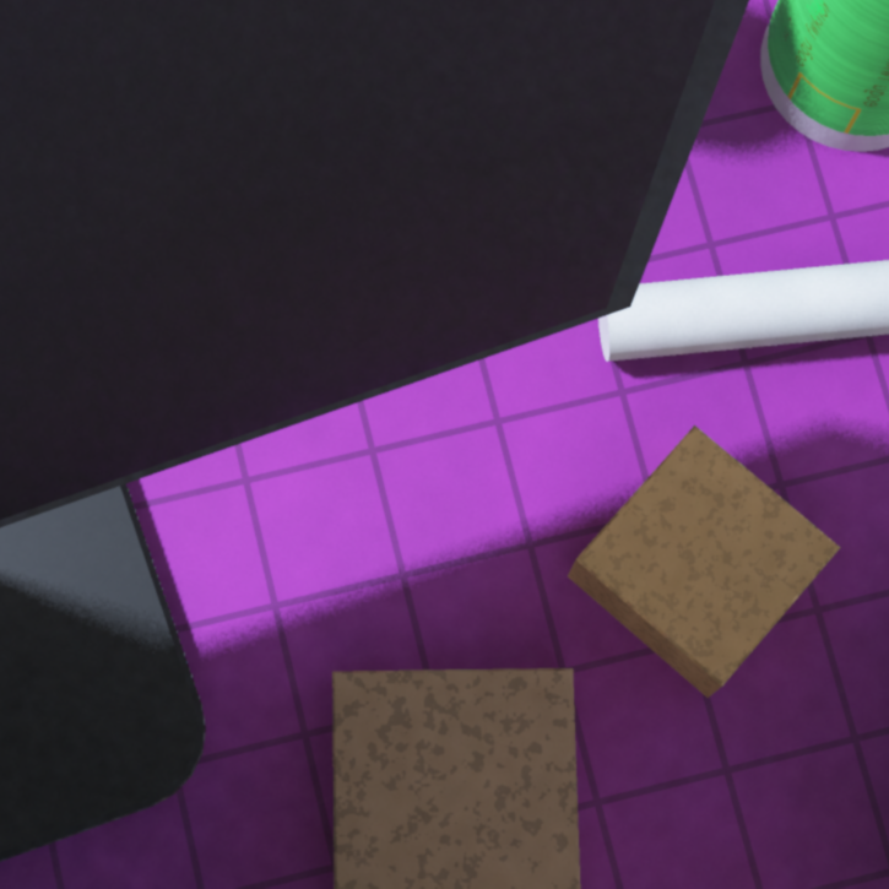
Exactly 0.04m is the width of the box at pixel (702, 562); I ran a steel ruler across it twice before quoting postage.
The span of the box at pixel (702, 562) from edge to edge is 0.04m.
